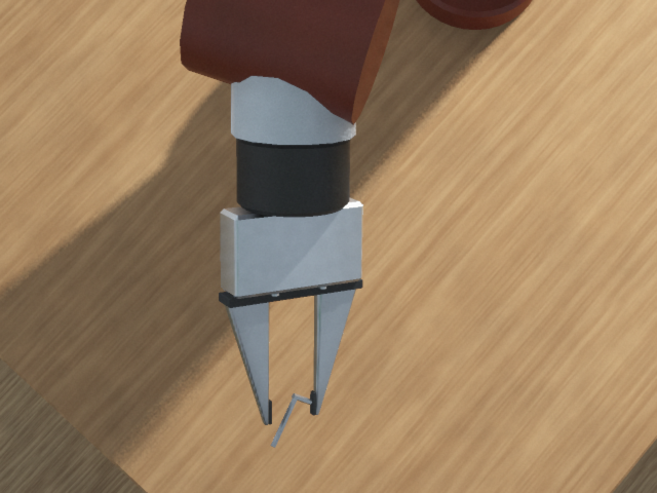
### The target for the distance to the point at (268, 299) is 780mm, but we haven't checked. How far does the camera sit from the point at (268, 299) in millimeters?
753mm

